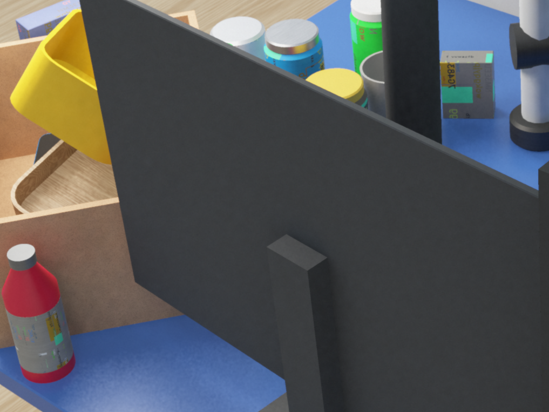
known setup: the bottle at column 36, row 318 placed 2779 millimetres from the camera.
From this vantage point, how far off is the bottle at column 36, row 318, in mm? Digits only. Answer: 2779
